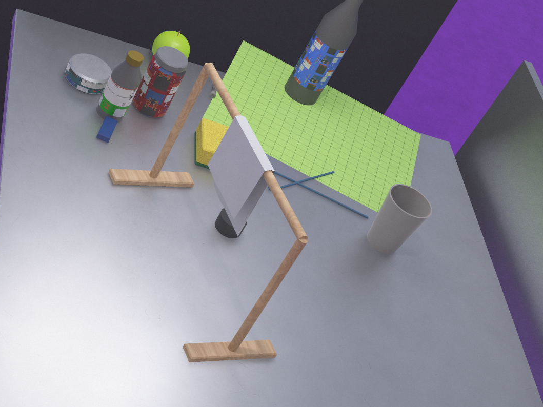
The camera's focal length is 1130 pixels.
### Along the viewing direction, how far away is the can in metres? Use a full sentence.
The z-distance from the camera to the can is 2.11 meters.

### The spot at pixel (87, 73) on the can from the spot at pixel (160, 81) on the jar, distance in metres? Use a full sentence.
As the crow flies, the spot at pixel (87, 73) on the can to the spot at pixel (160, 81) on the jar is 0.14 meters.

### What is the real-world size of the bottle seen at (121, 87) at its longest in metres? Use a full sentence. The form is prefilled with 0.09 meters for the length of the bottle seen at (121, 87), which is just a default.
Along its longest axis, the bottle seen at (121, 87) measures 0.13 meters.

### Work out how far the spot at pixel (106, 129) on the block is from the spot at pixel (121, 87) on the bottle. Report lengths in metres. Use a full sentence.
Measured point to point, the spot at pixel (106, 129) on the block and the spot at pixel (121, 87) on the bottle are 0.08 meters apart.

